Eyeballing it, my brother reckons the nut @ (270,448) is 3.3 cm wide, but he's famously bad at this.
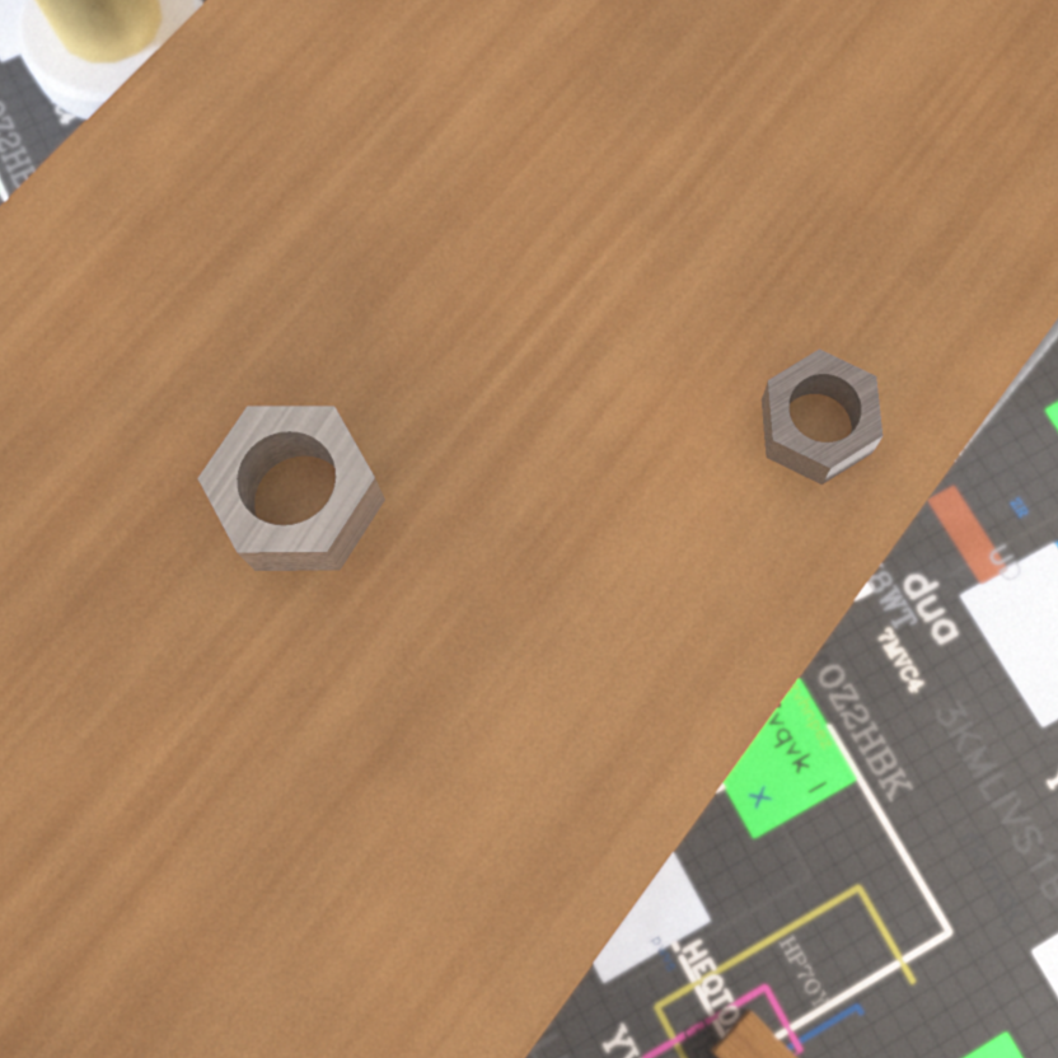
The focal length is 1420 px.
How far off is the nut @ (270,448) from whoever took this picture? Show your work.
True size: about 2.5 cm
Opposite edges: (224, 525), (360, 453)
Apparent size = sqrt((360 - 224)^2 + (525 - 453)^2) = 154 px
Distance from the camera = focal length * true size / apparent size = 1420 * 2.5 / 154 = 23.1 cm
